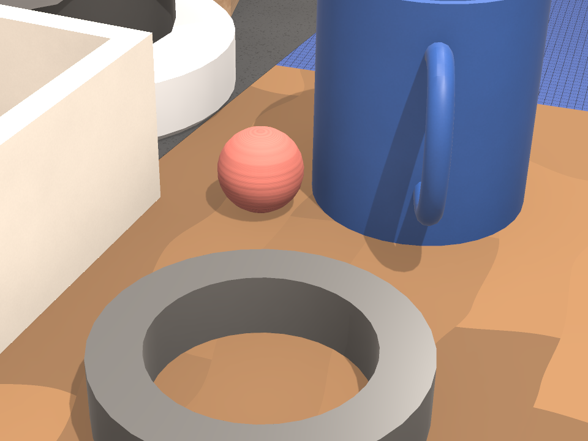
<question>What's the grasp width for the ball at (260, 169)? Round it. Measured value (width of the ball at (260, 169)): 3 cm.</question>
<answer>In reality, the ball at (260, 169) is 3 cm wide.</answer>
